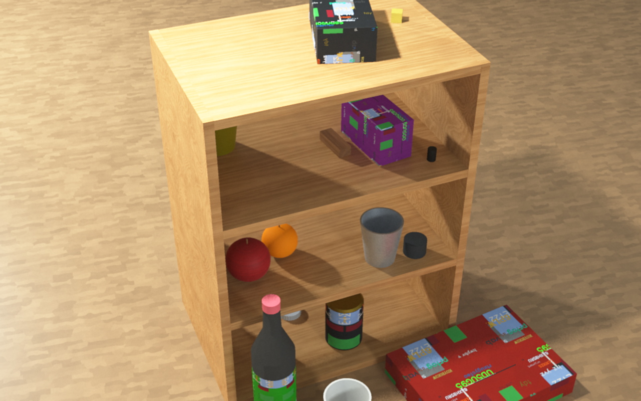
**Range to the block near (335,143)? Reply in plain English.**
The block near (335,143) sits 1.55 meters from the camera.

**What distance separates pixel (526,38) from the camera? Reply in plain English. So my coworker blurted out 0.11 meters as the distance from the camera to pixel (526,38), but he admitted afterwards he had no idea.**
The camera is separated from pixel (526,38) by 2.86 meters.

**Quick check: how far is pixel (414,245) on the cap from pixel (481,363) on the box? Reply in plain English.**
The 3D distance between pixel (414,245) on the cap and pixel (481,363) on the box comes to 0.26 meters.

